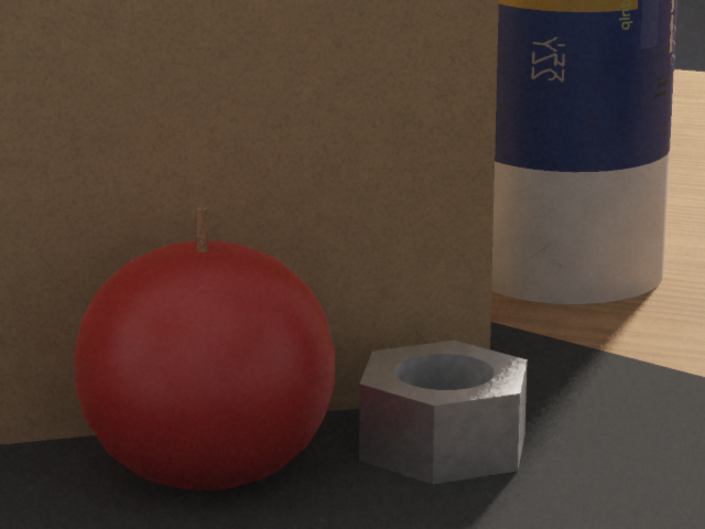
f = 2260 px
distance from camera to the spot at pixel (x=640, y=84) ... 64.5 centimetres
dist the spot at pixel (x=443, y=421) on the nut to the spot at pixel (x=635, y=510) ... 4.9 centimetres
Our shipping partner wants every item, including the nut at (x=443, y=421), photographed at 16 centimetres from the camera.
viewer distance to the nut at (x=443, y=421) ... 53.2 centimetres
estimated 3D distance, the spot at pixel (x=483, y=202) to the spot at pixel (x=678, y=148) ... 26.3 centimetres
